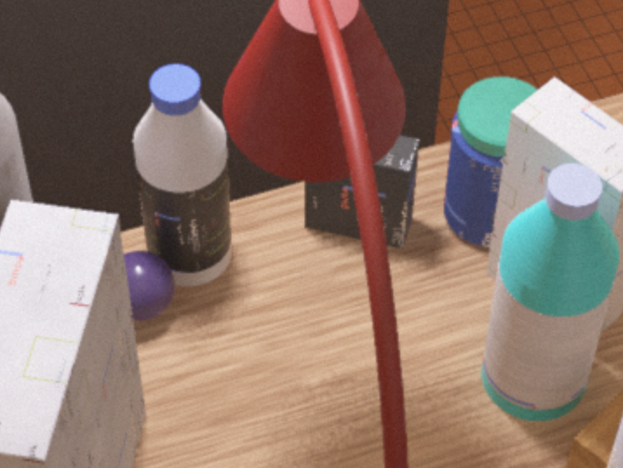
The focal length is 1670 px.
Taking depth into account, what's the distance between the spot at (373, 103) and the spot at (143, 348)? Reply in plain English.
The spot at (373, 103) and the spot at (143, 348) are 304 millimetres apart.
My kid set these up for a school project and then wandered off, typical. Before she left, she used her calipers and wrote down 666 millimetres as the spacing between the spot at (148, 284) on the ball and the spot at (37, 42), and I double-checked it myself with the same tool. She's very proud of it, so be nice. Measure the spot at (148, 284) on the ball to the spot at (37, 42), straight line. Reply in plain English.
The 3D distance between the spot at (148, 284) on the ball and the spot at (37, 42) comes to 666 millimetres.
